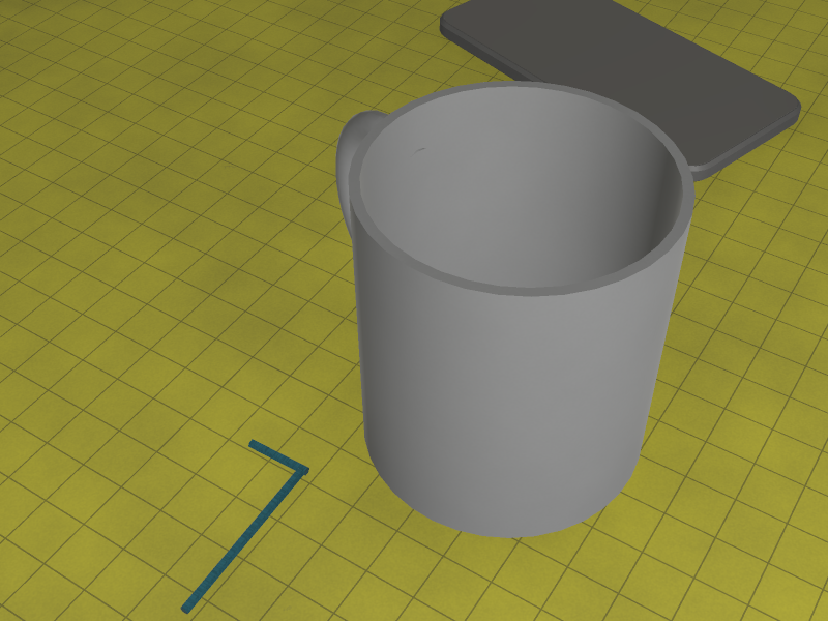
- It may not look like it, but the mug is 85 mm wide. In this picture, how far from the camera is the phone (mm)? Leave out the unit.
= 482
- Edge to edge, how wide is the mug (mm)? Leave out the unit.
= 85
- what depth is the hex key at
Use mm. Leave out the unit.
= 324
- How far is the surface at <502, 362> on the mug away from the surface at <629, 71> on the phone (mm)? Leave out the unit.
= 252
